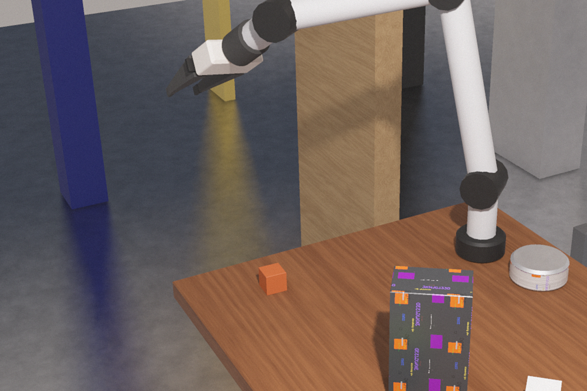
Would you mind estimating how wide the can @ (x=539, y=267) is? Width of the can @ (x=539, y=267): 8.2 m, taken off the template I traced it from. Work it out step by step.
8.2 m can't be right, so I'll go by the picture.
Distance from the camera ≈ 143.6 cm
Opposite edges: (510, 265), (568, 271)
Size in the image = √((568 - 510)² + (271 - 265)²) = 58 px
Focal length ≈ 990 px
Actual size = distance from the camera · size in the image / focal length = 143.6 · 58 / 990 = 8.4 cm
